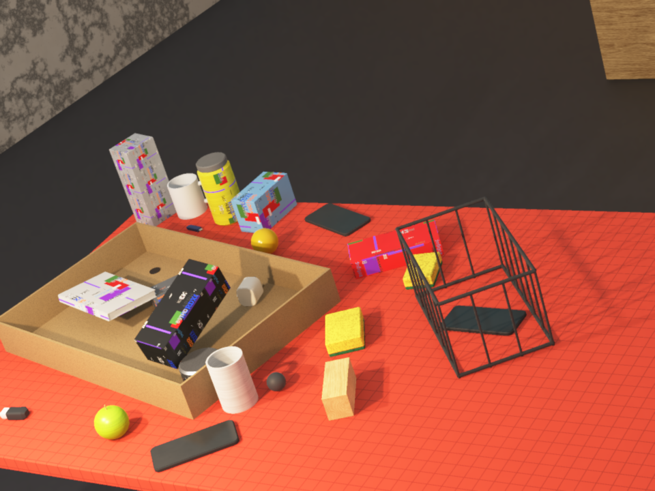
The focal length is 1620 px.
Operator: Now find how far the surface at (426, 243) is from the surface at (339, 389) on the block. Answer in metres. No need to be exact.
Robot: 0.5
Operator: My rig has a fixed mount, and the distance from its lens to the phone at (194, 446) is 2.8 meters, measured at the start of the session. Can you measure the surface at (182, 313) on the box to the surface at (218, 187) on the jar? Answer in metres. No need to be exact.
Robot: 0.5
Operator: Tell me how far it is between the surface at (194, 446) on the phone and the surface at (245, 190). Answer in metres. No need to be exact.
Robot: 0.8
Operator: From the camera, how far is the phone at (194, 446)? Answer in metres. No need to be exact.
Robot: 2.8
